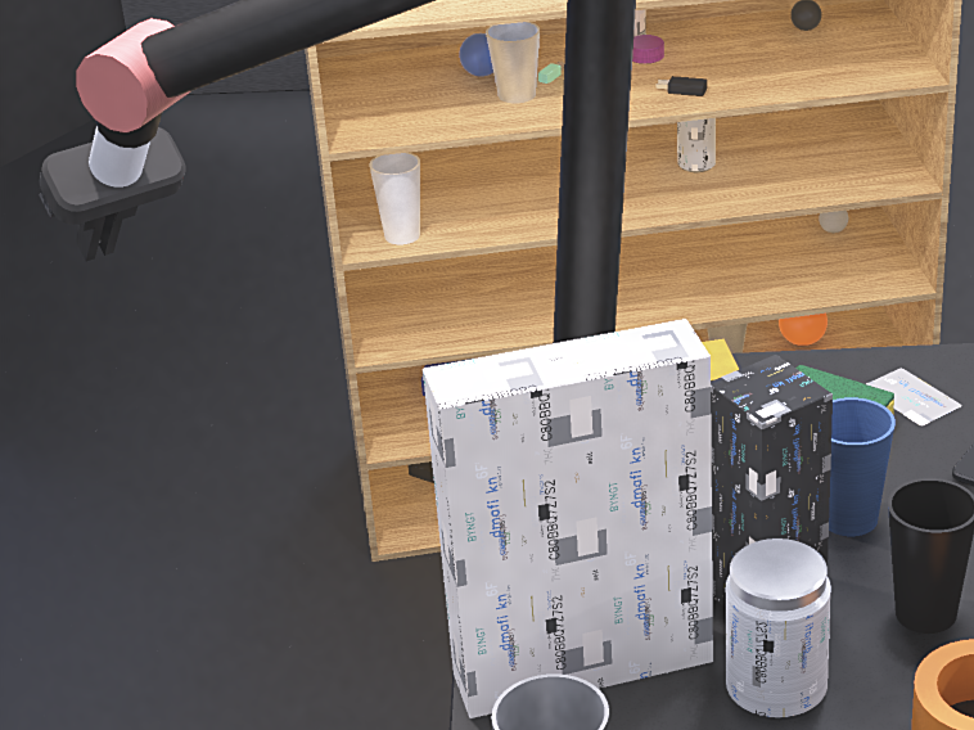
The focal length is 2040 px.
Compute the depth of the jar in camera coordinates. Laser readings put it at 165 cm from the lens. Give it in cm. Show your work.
Distance from the camera: about 165.0 cm (as stated)
Answer: 165.0 cm
